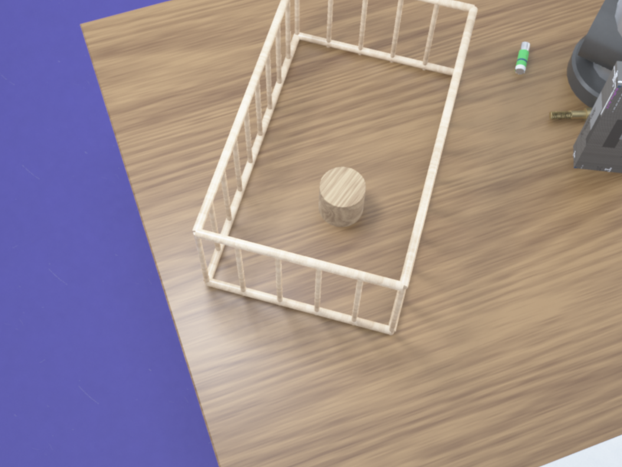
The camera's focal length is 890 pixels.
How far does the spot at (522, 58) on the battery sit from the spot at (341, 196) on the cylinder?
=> around 37.1 centimetres
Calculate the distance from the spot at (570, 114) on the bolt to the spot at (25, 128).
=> around 131 centimetres
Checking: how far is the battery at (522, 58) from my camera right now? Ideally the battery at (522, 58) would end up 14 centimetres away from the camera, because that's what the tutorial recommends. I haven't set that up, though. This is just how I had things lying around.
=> around 128.7 centimetres
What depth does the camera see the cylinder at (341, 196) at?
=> around 113.3 centimetres
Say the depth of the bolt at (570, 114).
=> around 124.5 centimetres
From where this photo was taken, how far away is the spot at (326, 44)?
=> around 130.1 centimetres
